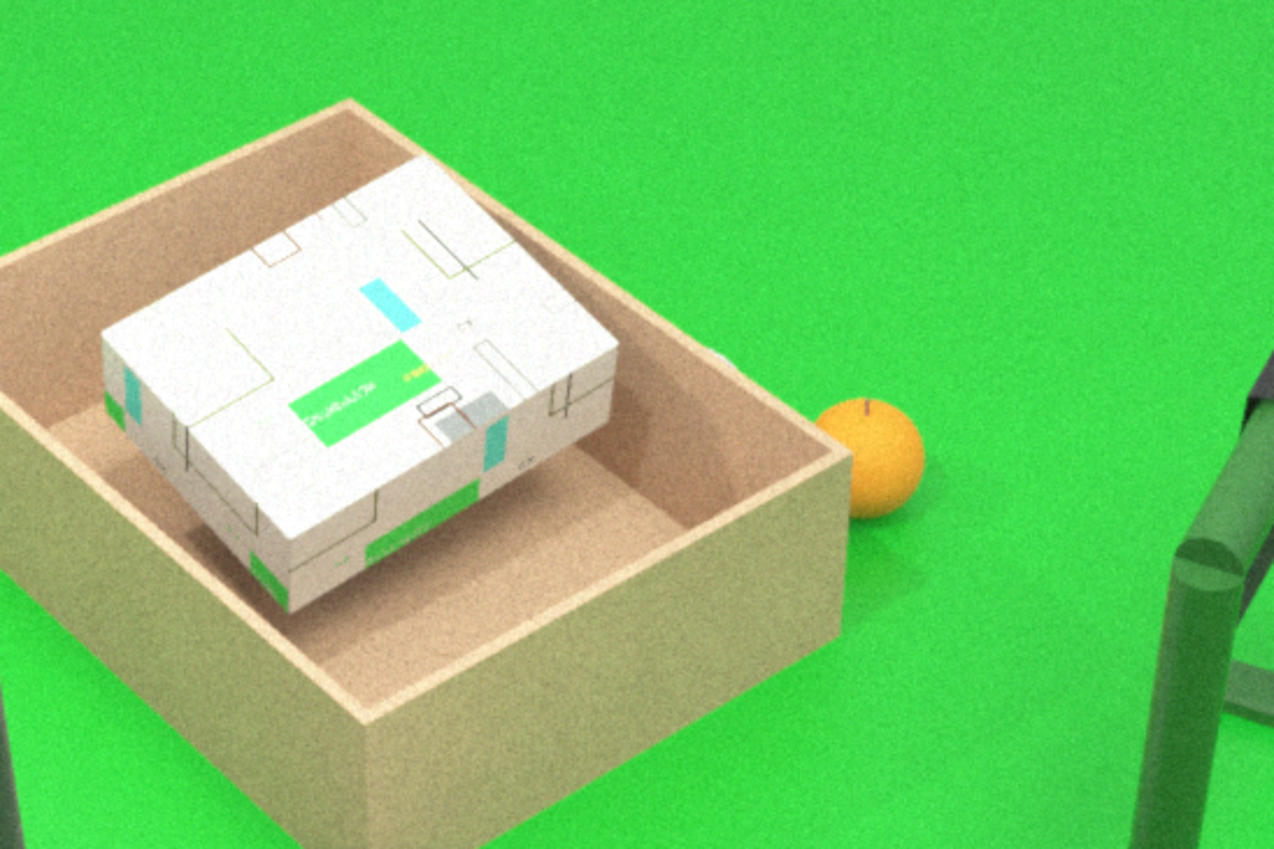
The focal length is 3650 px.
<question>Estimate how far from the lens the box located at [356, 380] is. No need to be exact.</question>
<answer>~1.8 meters</answer>
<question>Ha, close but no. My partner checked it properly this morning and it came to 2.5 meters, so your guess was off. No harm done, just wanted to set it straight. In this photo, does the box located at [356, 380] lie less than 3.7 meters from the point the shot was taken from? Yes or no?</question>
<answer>yes</answer>
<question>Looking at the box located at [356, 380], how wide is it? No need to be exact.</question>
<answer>~0.3 meters</answer>
